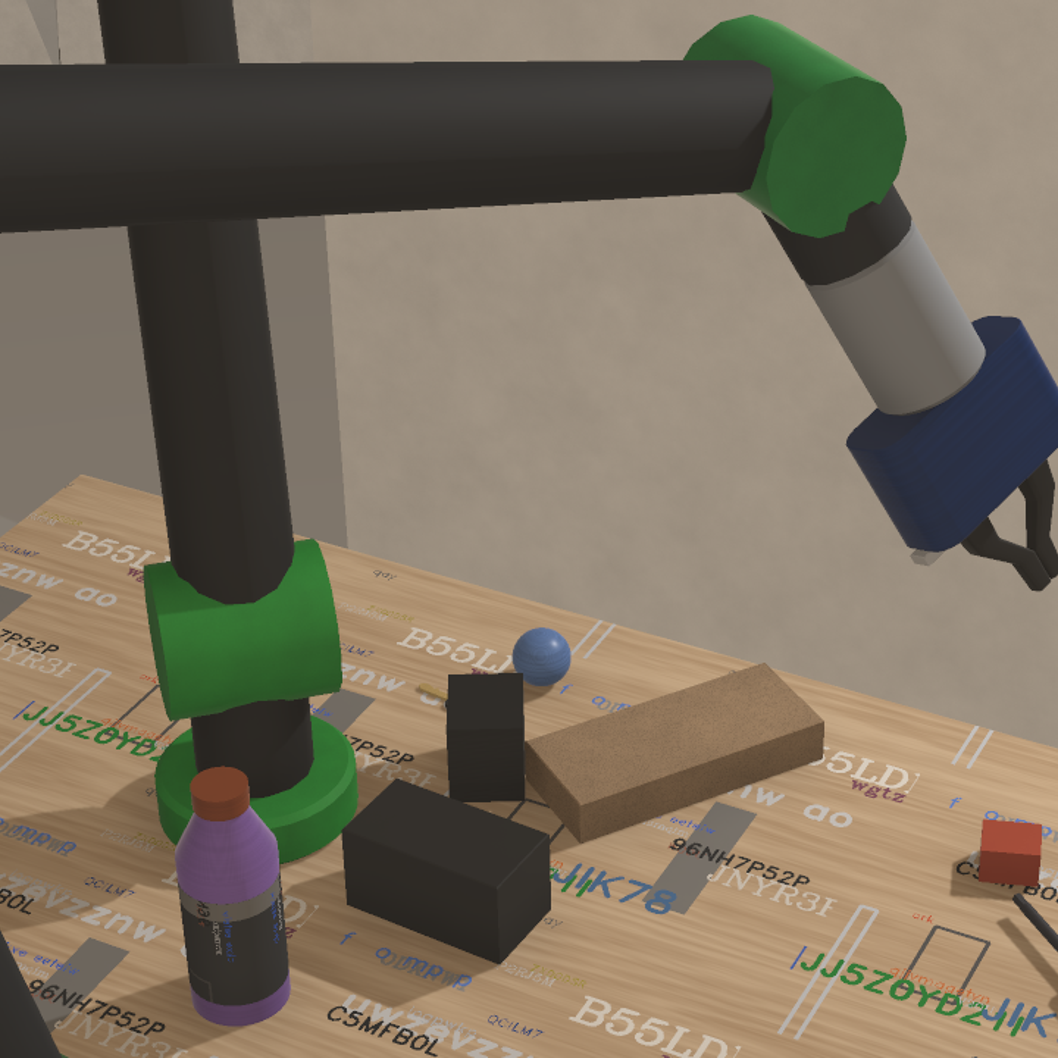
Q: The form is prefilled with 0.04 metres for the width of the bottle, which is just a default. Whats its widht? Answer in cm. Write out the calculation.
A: Distance: about 144.4 cm
Edges: (179, 901), (281, 891)
Span in the image = sqrt((281 - 179)^2 + (901 - 891)^2) = 102 px
Focal length: about 2720 px
Physical span = distance * span in the image / focal length = 144.4 * 102 / 2720 = 5.4 cm
